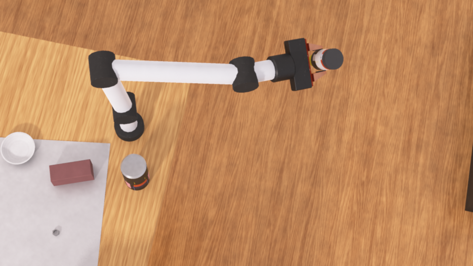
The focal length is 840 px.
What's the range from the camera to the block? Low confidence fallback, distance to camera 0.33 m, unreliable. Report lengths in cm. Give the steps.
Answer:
Actual size: about 5.6 cm
Edge pixels: (70, 162), (73, 183)
Size in pixels = sqrt((73 - 70)^2 + (183 - 162)^2) = 21 px
Depth = focal length * actual size / size in pixels = 840 * 5.6 / 21 = 224.0 cm
